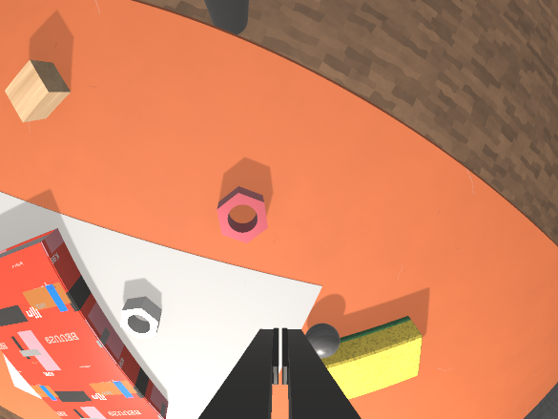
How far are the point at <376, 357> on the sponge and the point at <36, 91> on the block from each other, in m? I'd say 0.34 m.
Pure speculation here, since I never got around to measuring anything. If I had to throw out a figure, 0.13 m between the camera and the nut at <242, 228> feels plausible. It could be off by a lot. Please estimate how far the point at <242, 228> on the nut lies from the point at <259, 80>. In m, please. Around 0.103 m, point to point.
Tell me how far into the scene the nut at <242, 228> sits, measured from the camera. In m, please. It's about 0.218 m away.
